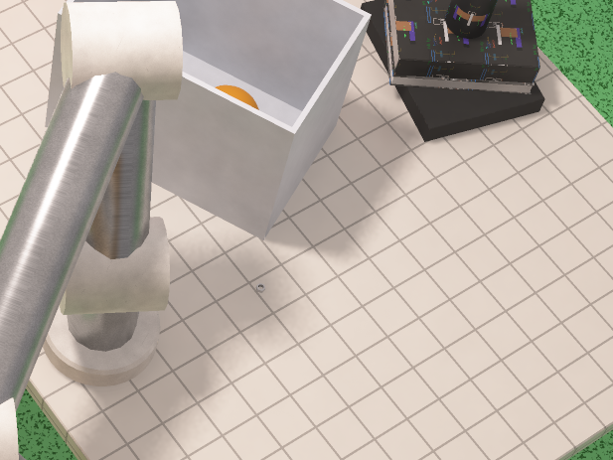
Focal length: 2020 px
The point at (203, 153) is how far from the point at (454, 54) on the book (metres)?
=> 0.37 m.
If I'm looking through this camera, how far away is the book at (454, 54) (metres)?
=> 2.5 m.
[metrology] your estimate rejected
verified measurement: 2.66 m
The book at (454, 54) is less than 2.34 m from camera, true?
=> No.
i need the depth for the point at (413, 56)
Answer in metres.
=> 2.65 m.
